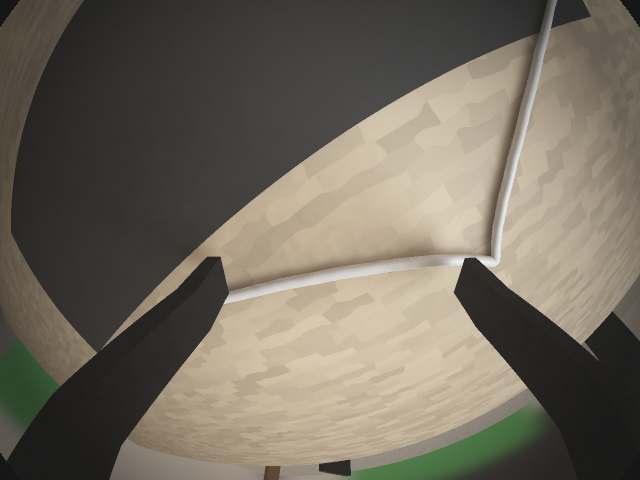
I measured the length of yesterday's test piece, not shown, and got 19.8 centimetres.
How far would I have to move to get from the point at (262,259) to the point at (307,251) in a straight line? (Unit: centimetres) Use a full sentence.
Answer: The direct distance between the point at (262,259) and the point at (307,251) works out to 2.3 centimetres.
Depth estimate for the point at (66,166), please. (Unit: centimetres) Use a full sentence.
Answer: Measured from the camera, the point at (66,166) is 9.1 centimetres away.
